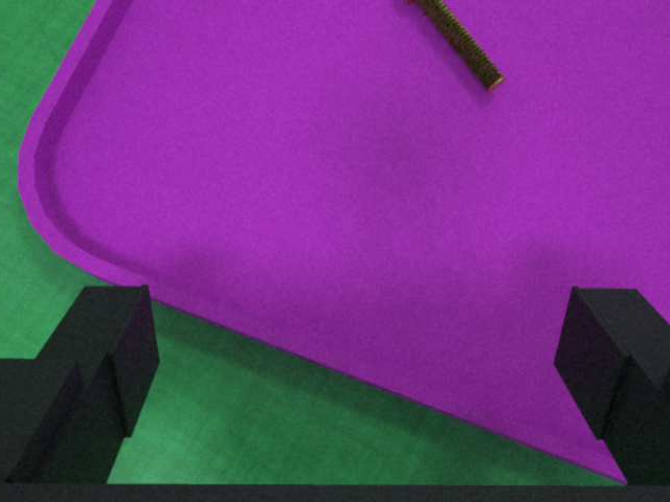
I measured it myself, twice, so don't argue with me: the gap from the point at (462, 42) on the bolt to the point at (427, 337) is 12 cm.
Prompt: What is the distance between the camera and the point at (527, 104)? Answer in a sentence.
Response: That's 25 cm.

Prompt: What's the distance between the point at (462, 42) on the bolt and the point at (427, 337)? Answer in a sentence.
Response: You said it's 12 cm.

